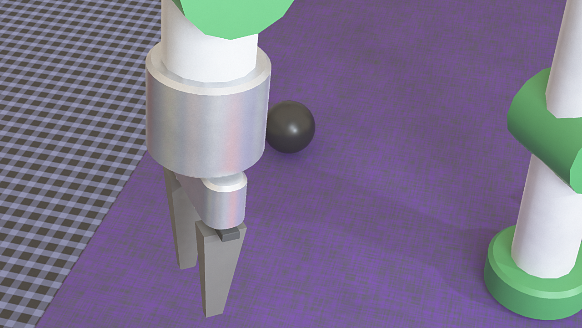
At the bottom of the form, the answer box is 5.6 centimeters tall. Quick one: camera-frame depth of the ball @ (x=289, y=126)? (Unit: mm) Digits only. 974
